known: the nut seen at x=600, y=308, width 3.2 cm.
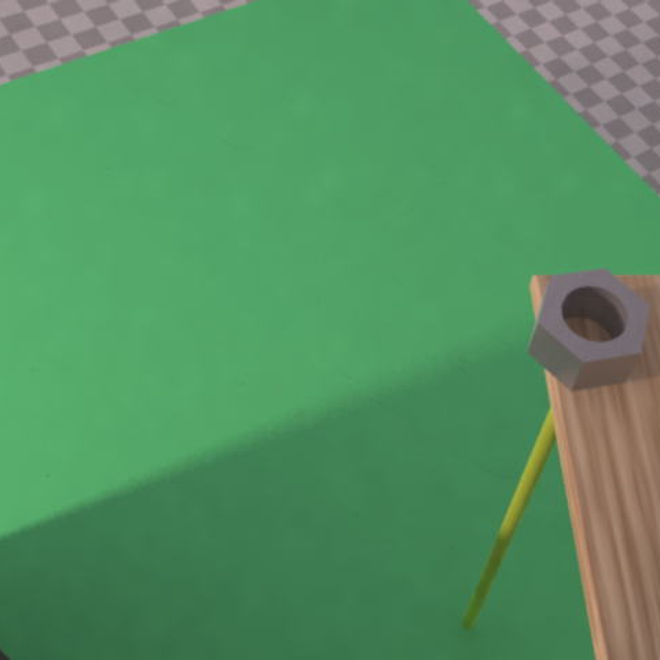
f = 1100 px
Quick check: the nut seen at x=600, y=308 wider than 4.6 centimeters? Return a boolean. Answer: false
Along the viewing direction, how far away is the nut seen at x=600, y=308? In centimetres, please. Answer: 34.4 centimeters
